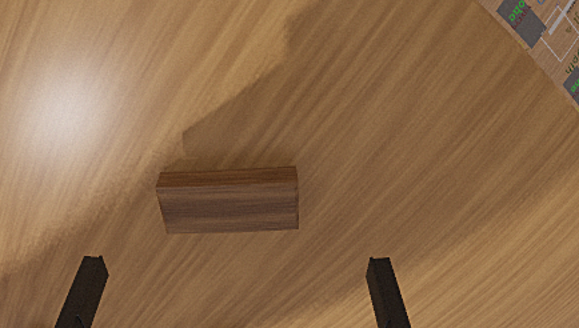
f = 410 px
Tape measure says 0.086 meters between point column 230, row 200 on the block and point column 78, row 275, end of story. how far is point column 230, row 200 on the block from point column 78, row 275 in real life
0.086 meters.
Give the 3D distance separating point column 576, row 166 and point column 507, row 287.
0.123 meters.
